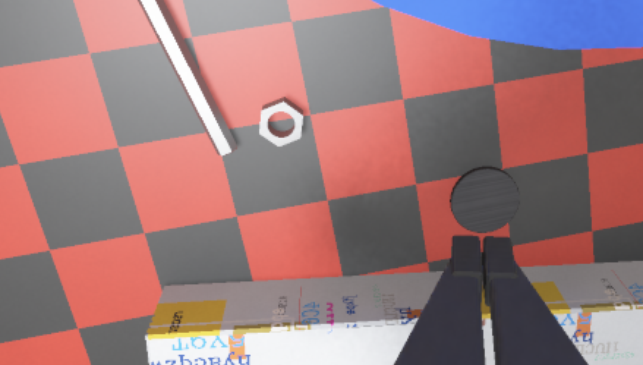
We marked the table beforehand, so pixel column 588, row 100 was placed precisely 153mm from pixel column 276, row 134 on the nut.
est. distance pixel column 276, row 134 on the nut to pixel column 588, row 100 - 153mm
